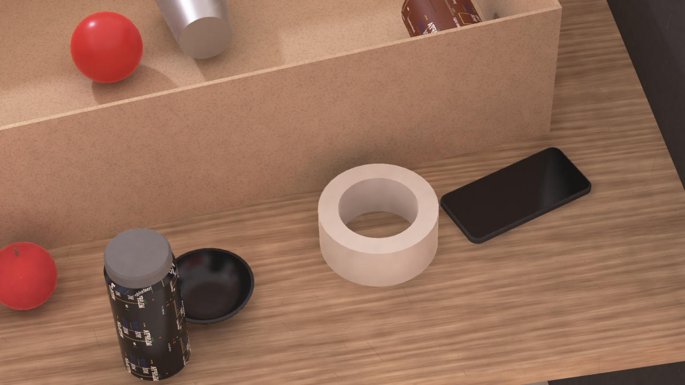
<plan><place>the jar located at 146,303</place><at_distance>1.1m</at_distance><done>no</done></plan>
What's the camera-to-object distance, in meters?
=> 1.32m
